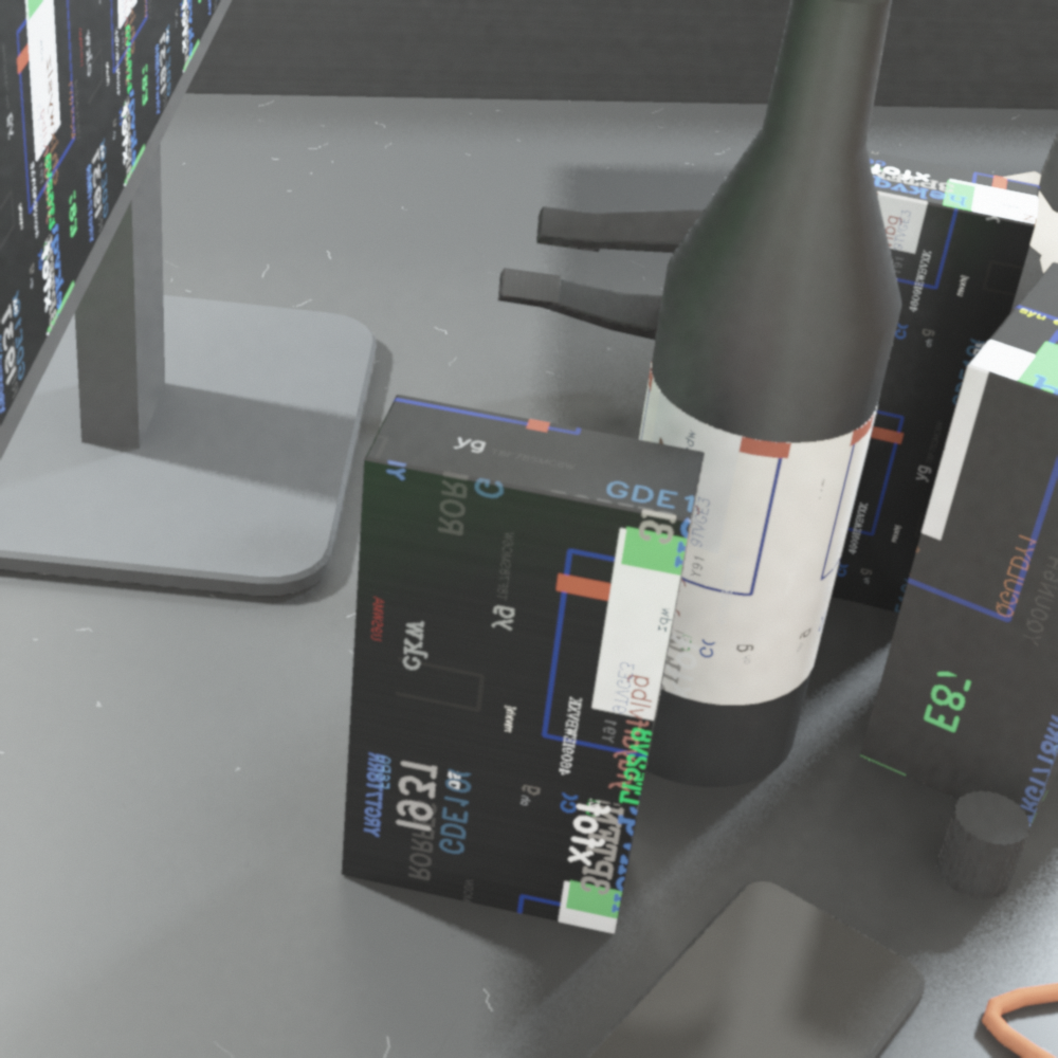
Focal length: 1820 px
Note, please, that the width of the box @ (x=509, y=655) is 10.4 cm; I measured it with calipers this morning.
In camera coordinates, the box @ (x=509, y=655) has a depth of 60.5 cm.
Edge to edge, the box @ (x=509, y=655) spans 10.4 cm.
